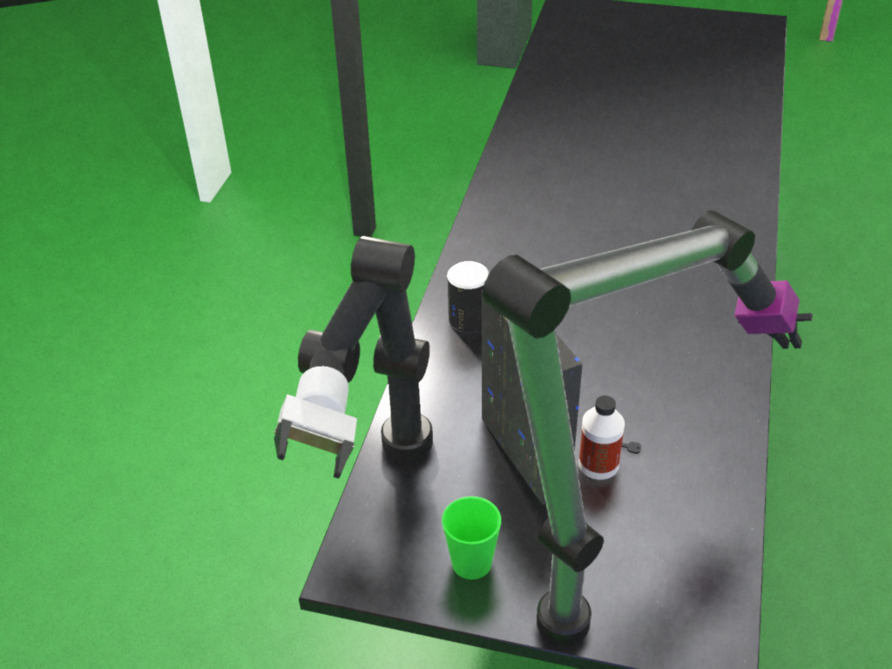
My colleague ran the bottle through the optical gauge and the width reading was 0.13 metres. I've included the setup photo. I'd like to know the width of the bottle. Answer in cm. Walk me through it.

Physical span ≈ 13.0 cm (given)
Answer: 13.0 cm
